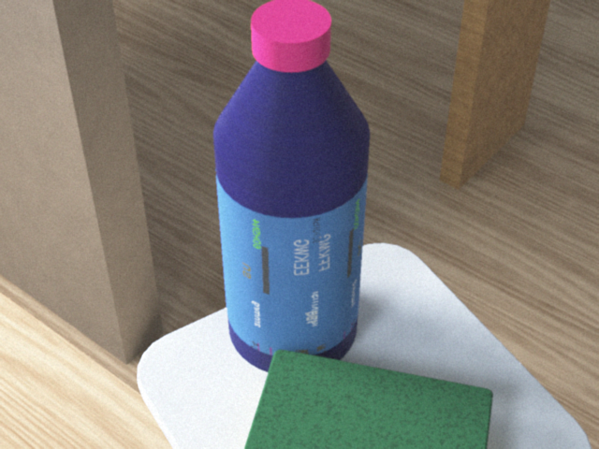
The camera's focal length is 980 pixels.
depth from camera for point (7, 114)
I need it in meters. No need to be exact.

Somewhere near 1.5 metres.

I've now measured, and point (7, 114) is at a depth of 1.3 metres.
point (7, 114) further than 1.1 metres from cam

yes

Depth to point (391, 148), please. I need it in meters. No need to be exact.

It's 1.91 metres away.

